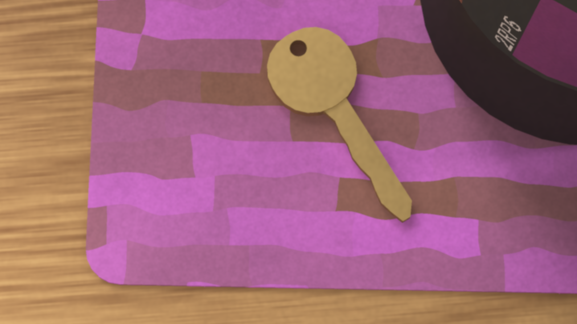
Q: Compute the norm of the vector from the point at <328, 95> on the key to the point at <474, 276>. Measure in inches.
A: 2.1 in
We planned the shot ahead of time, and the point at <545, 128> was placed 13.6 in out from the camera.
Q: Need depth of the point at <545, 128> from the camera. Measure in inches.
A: 13.6 in
